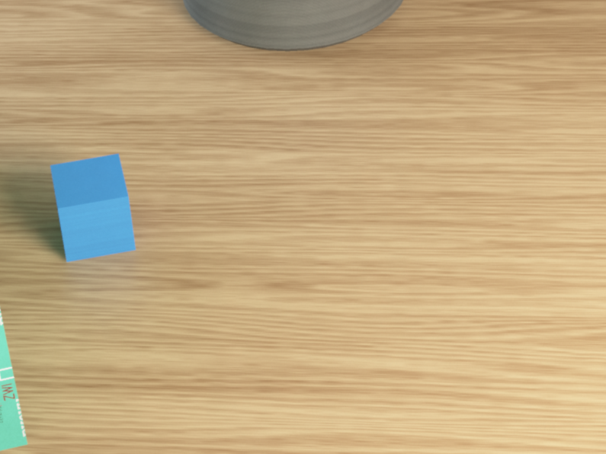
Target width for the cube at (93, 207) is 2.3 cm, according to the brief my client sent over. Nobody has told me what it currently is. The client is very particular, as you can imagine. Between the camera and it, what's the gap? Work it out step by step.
Actual size ≈ 2.6 cm
Endpoints: (59, 213), (128, 201)
Apparent size = √((128 − 59)² + (213 − 201)²) = 70 px
Focal length ≈ 1700 px
Distance from the camera = focal length × actual size ÷ apparent size = 1700 × 2.6 ÷ 70 = 63.1 cm
